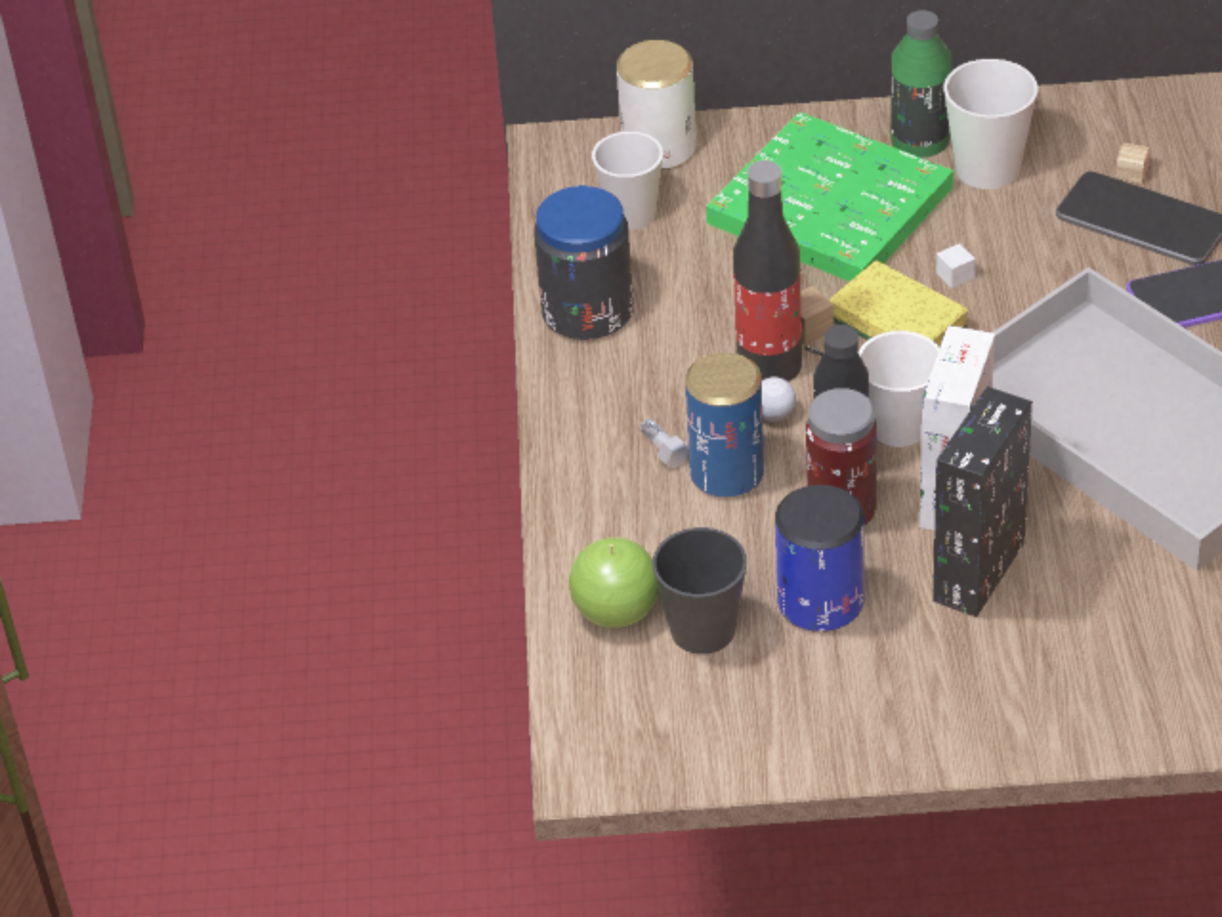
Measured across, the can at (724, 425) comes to 0.06 meters.
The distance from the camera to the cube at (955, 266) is 2.9 meters.
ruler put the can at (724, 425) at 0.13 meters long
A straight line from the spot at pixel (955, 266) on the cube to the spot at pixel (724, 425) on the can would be 0.35 meters long.
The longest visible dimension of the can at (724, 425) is 0.13 meters.
